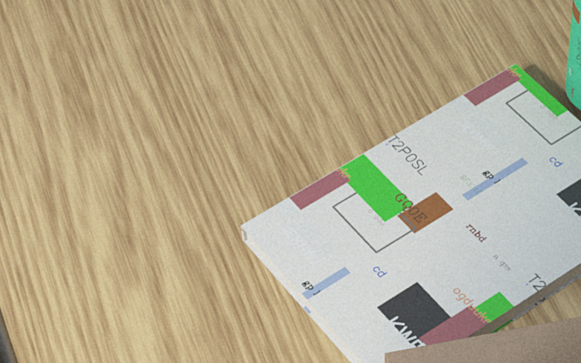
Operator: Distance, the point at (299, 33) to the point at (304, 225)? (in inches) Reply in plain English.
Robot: Looks like 7 in.
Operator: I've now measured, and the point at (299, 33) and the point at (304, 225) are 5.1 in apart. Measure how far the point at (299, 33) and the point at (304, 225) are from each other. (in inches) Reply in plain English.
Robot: I get 5.1 in.
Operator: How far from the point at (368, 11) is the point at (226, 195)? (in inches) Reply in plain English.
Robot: Straight line: 5.3 in.
